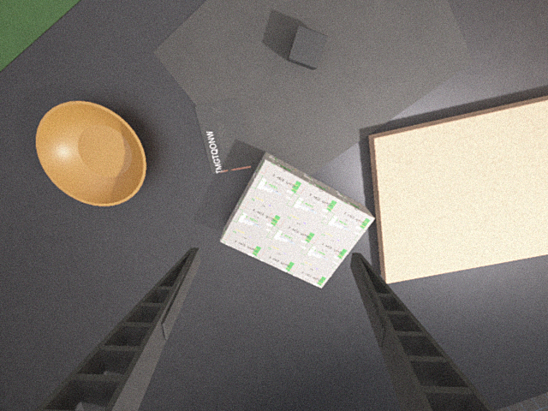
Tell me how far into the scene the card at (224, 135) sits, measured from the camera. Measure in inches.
14.2
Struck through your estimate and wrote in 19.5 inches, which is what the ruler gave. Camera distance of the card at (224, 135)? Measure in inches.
19.5
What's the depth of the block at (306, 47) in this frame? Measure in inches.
16
